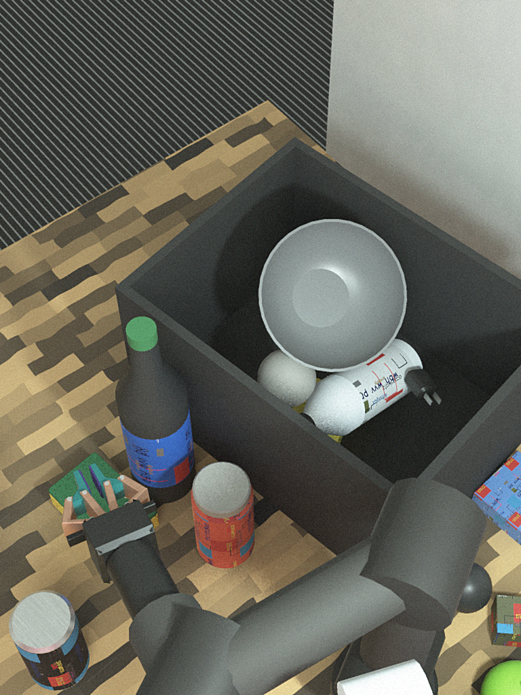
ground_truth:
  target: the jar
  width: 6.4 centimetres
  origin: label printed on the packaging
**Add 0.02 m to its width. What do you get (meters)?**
0.084

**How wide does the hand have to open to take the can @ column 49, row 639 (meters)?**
0.064

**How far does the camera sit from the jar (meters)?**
1.214

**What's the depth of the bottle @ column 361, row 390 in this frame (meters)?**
1.325

